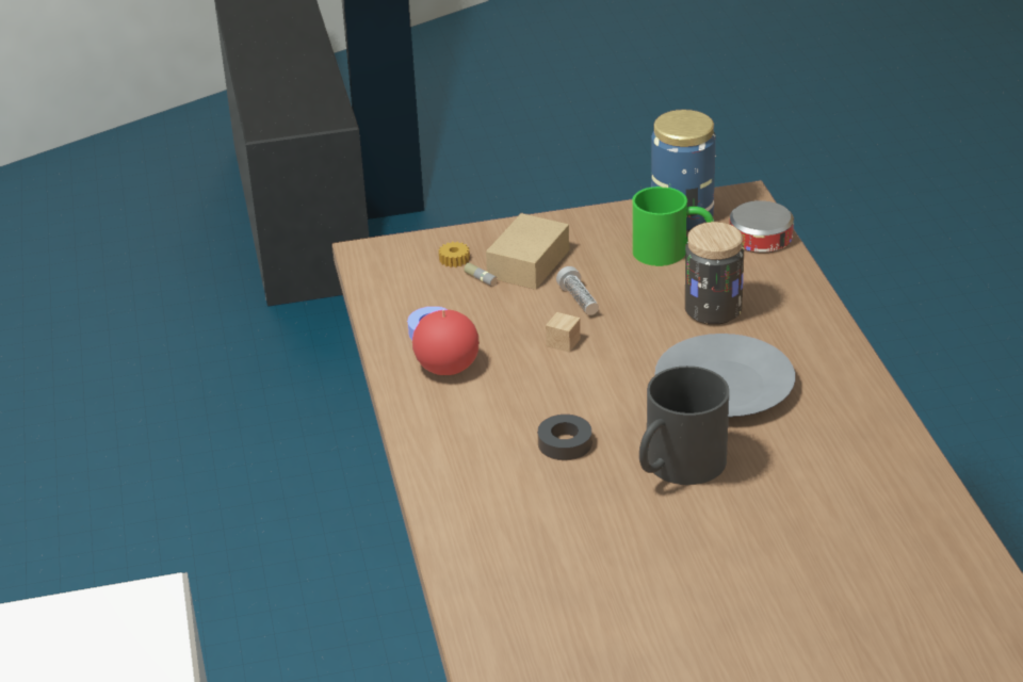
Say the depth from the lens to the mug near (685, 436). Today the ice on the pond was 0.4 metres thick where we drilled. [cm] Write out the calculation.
Actual size: about 9.2 cm
Edge pixels: (647, 422), (727, 427)
Apparent size = sqrt((727 - 647)^2 + (427 - 422)^2) = 80 px
Focal length: about 1870 px
Depth = focal length * actual size / apparent size = 1870 * 9.2 / 80 = 215.1 cm
